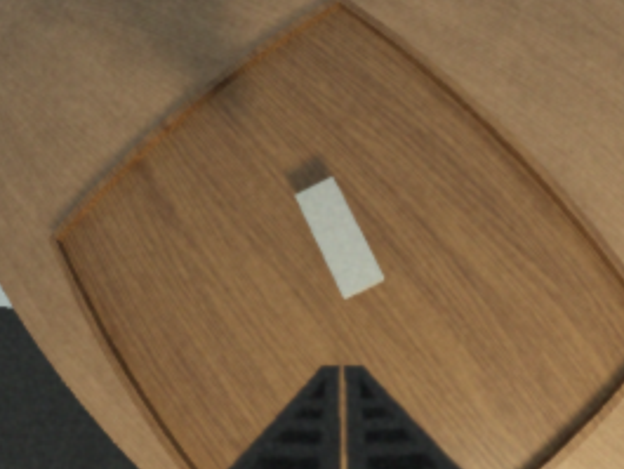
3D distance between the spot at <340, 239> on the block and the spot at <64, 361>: 0.21 m.
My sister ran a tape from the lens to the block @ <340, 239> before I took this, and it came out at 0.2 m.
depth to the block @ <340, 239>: 0.2 m.
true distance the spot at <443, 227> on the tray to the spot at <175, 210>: 0.16 m.
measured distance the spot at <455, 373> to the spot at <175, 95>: 0.25 m.
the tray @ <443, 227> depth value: 0.21 m.
